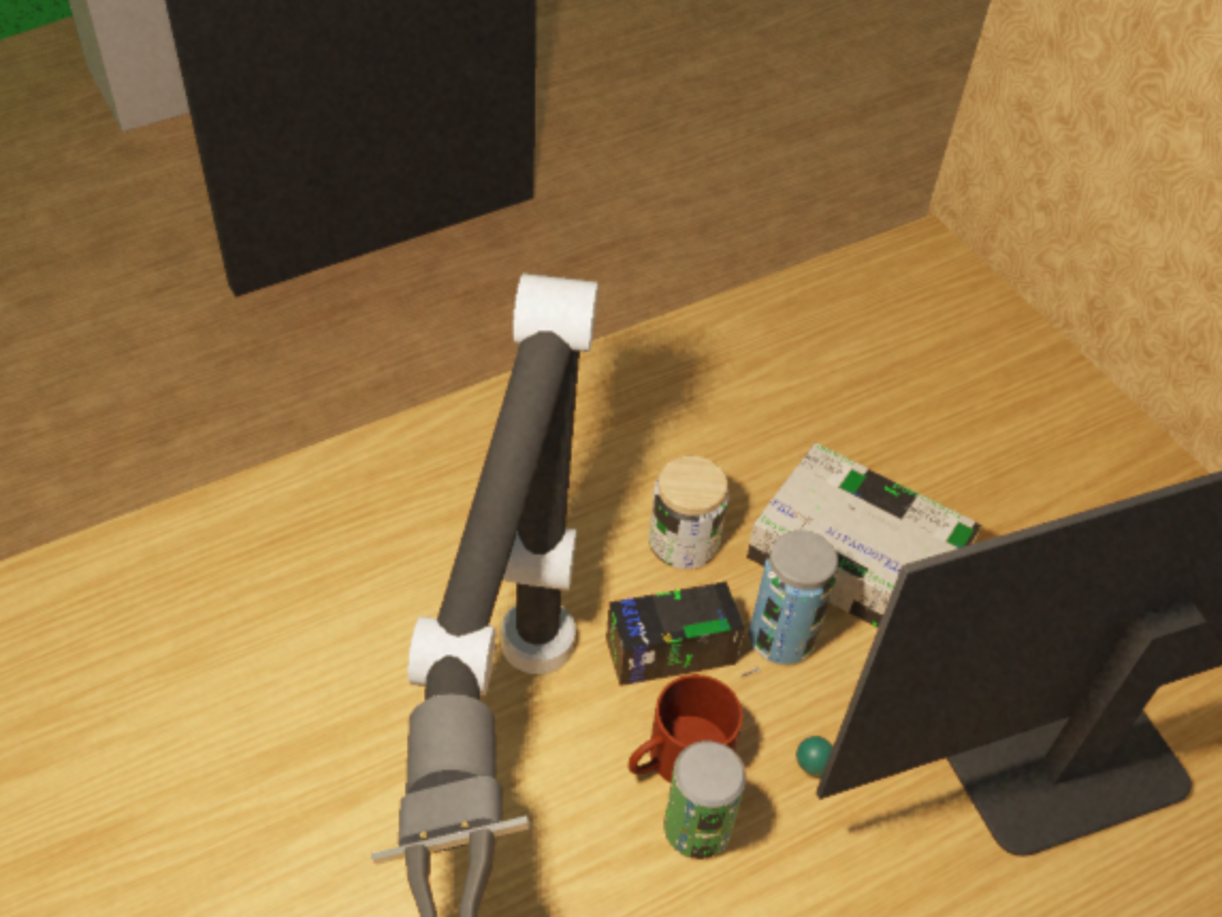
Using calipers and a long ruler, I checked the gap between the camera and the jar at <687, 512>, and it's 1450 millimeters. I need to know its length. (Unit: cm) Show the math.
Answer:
Depth = 145.0 cm (your figure)
Endpoints: (679, 565), (697, 456)
Size in the image = sqrt((697 - 679)^2 + (565 - 456)^2) = 110 px
Focal length ≈ 1370 px
Actual size = depth * size in the image / focal length = 145.0 * 110 / 1370 = 11.6 cm
